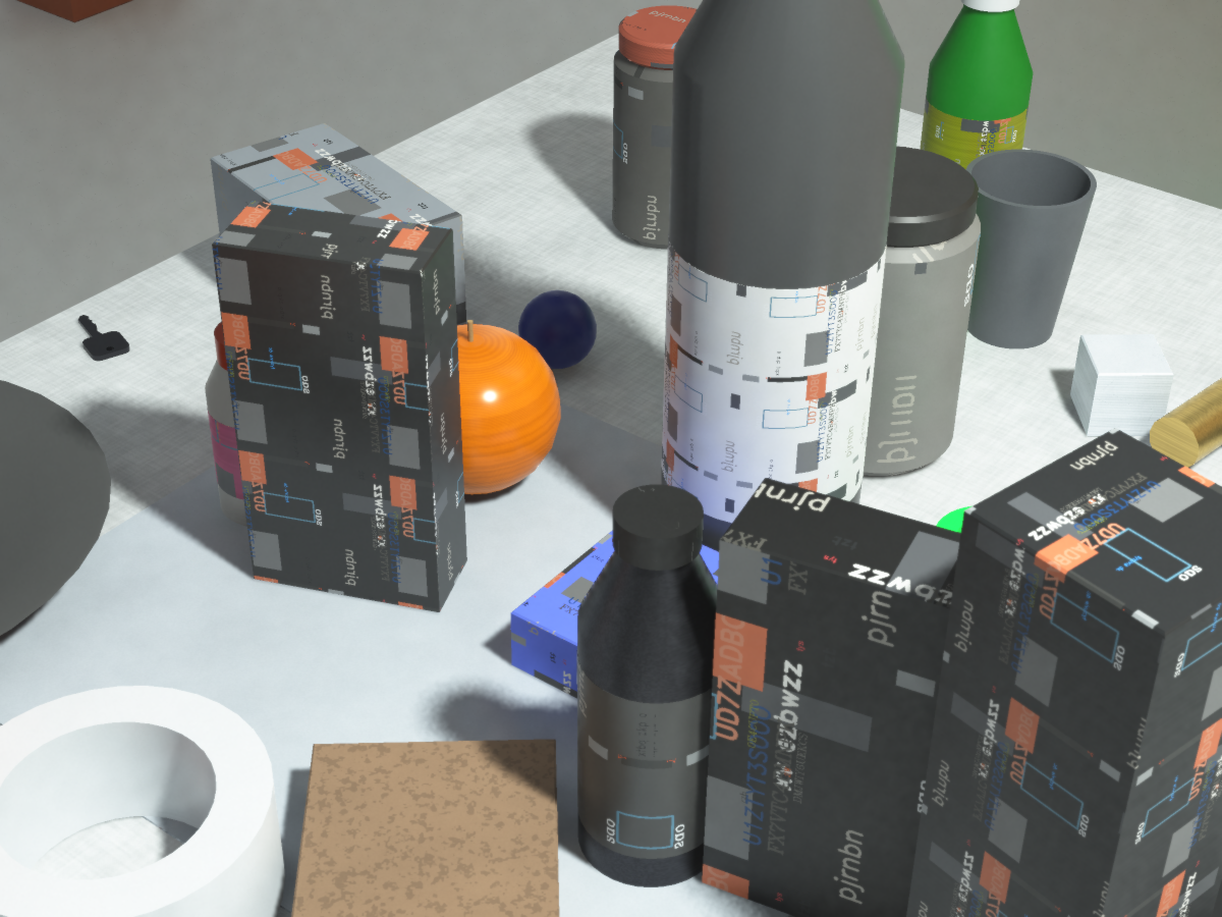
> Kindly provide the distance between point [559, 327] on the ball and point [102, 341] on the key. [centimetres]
about 24.1 cm
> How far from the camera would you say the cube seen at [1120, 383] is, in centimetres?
about 92.4 cm
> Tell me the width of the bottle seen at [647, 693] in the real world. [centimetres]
about 4.7 cm
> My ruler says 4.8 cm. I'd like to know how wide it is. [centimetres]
4.8 cm
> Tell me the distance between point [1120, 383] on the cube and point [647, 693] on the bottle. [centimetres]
about 38.9 cm
